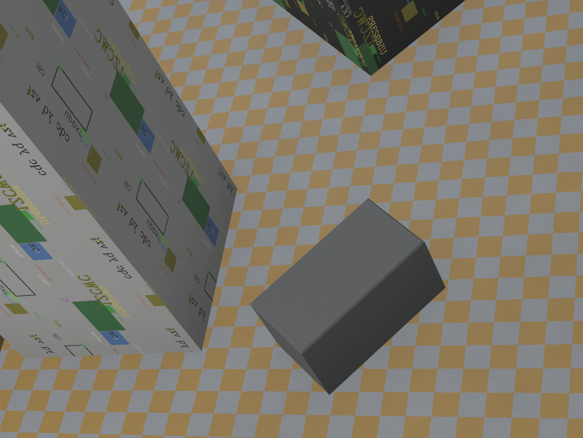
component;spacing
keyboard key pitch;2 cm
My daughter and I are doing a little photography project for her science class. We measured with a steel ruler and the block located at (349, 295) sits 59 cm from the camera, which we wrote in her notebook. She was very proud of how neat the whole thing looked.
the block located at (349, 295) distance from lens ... 59 cm
